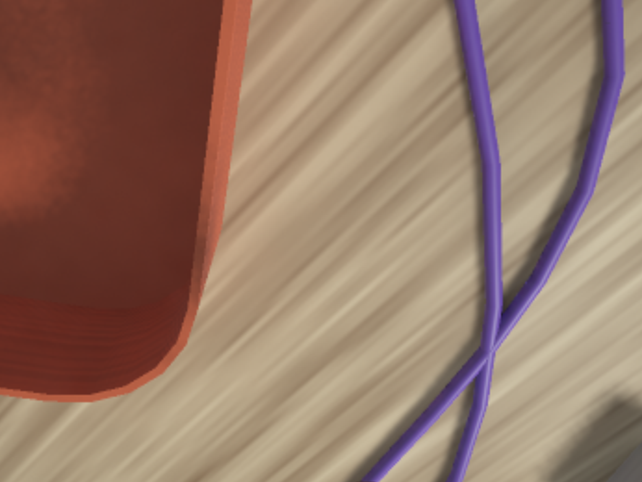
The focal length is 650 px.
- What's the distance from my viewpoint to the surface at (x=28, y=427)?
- 20.2 centimeters.
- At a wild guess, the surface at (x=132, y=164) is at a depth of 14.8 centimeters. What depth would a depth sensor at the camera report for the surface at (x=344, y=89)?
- 15.4 centimeters.
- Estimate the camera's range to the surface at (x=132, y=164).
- 15.9 centimeters.
